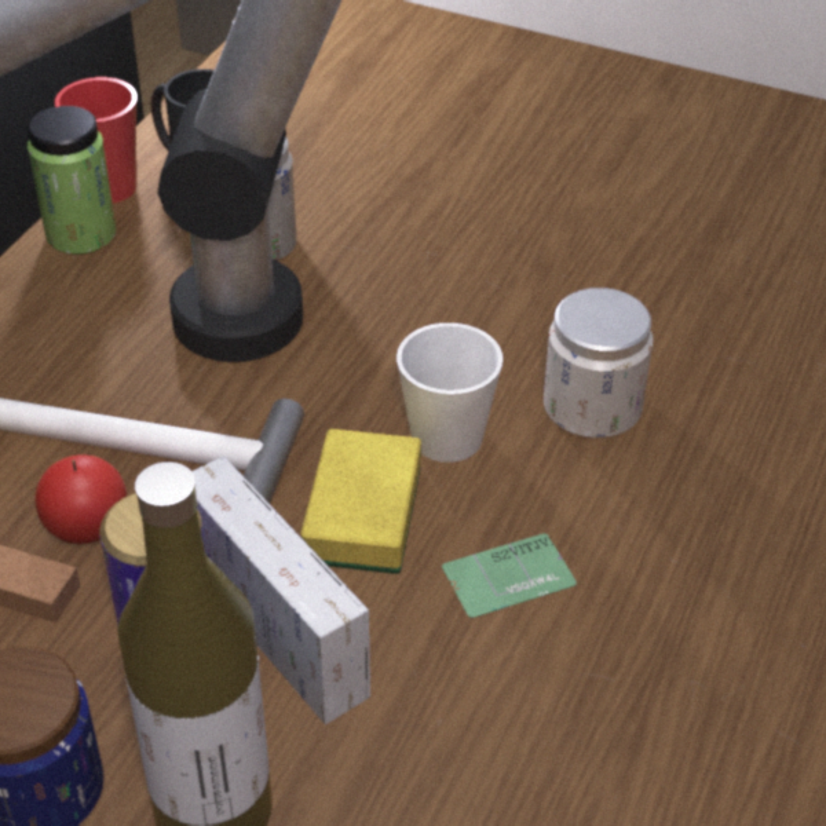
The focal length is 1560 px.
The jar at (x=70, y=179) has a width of 62 mm.
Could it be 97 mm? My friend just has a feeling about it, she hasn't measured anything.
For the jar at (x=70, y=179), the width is 62 mm.
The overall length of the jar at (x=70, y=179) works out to 131 mm.
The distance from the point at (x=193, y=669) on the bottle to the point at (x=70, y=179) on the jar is 635 mm.
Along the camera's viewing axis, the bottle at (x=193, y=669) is 848 mm out.
